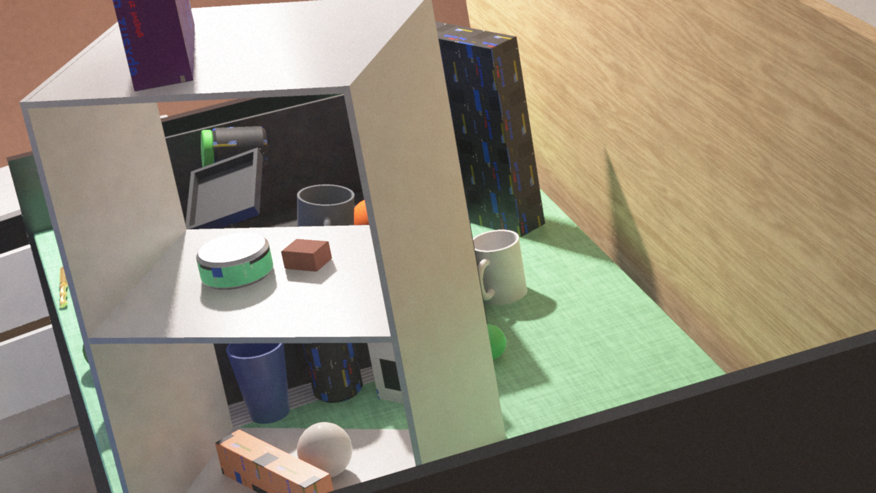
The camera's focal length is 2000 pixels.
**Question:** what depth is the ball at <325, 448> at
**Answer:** In camera coordinates, the ball at <325, 448> has a depth of 237 cm.

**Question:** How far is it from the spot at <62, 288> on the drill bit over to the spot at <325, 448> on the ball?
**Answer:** In the real scene, the spot at <62, 288> on the drill bit and the spot at <325, 448> on the ball are separated by 82 cm, point to point.

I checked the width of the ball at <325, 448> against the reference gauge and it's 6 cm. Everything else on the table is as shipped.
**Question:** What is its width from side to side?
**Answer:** Width-wise, the ball at <325, 448> comes in at 6 cm.

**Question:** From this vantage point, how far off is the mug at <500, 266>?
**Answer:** In camera coordinates, the mug at <500, 266> has a depth of 257 cm.

